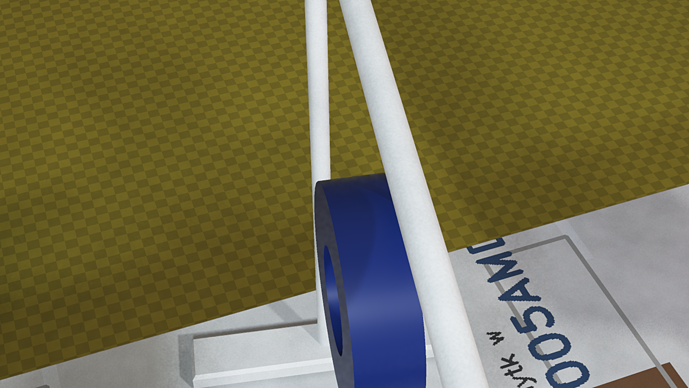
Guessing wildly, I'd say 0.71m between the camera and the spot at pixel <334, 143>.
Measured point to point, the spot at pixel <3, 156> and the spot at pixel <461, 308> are 1.73m apart.
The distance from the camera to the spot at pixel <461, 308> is 0.22m.
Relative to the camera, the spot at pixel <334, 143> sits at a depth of 1.85m.
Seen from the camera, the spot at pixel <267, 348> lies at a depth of 0.6m.
